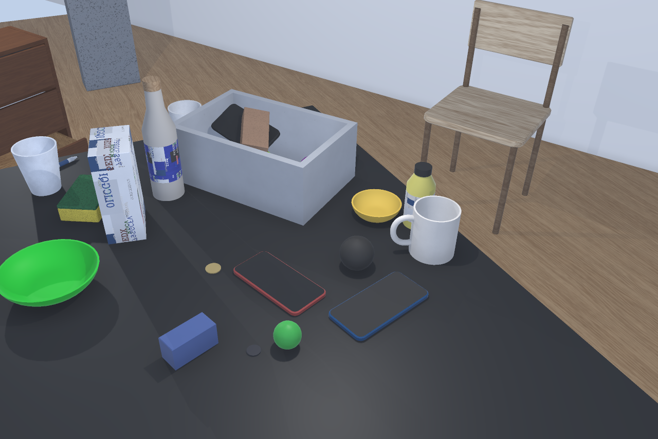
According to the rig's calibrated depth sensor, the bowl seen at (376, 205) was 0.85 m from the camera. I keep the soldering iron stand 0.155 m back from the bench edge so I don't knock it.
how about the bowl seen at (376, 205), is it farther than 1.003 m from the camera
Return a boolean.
False
